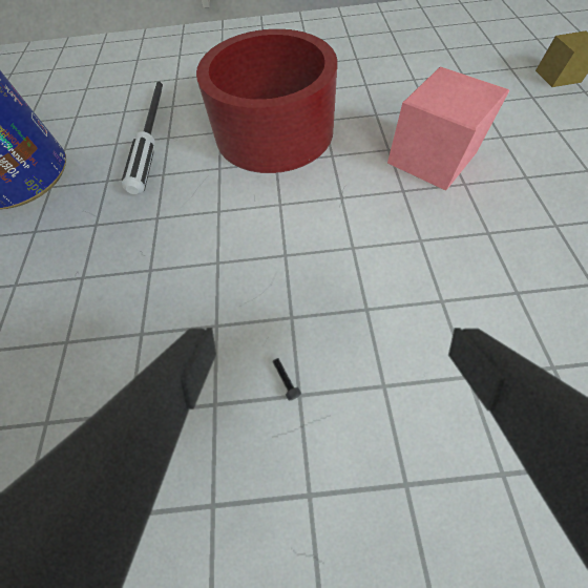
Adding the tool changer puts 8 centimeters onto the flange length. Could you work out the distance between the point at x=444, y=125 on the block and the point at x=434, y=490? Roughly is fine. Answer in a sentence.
Going straight from the point at x=444, y=125 on the block to the point at x=434, y=490 covers 19 centimeters.
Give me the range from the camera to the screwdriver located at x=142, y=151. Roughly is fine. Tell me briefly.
The depth of the screwdriver located at x=142, y=151 is 23 centimeters.
